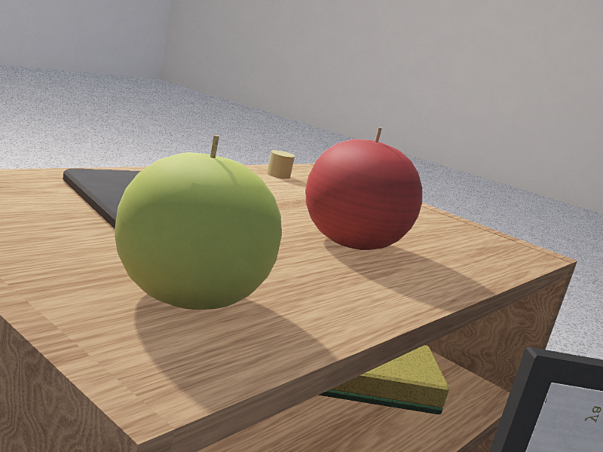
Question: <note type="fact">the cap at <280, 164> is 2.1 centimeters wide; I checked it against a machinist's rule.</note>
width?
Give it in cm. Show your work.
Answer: Actual size = 2.1 cm, as given
No estimate is needed, so the answer is 2.1 cm.
